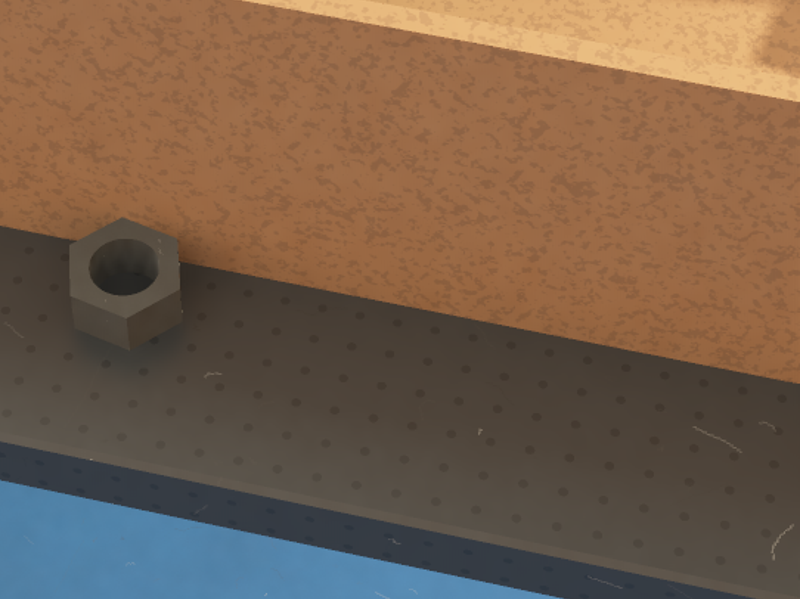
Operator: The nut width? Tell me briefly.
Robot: About 3.2 cm.
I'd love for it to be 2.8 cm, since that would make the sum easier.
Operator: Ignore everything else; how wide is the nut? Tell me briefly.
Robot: Around 3.2 cm across.
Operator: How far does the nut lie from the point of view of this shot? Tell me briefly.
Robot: Roughly 62.2 cm from the viewpoint.
